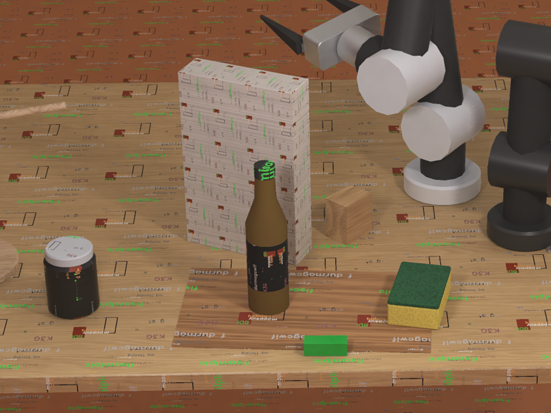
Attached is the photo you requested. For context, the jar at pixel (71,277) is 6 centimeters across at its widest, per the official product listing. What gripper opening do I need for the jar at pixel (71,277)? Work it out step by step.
Actual size: about 6.0 cm (from the question)
No estimate is needed, so the answer is 6.0 cm.
